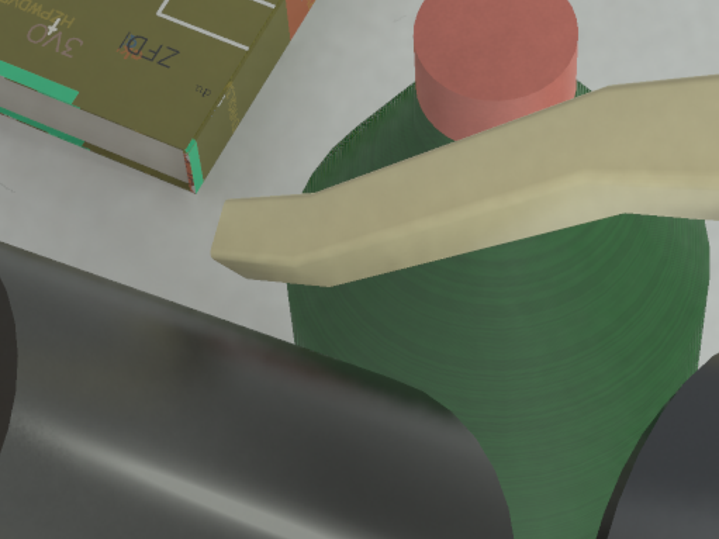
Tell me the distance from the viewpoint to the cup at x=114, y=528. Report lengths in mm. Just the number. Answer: 366
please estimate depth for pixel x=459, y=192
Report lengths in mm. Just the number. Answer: 385
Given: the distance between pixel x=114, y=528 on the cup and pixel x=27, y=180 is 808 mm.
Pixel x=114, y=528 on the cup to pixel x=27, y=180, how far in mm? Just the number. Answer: 808
